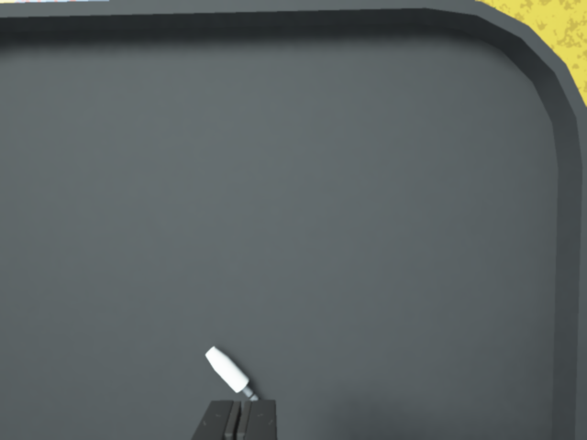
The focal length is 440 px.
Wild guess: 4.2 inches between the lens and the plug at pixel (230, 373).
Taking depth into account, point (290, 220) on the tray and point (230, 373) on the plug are 2.8 inches apart.
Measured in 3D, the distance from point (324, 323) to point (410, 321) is 1.5 inches.
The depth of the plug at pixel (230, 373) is 7.4 inches.
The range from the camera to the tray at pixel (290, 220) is 7.5 inches.
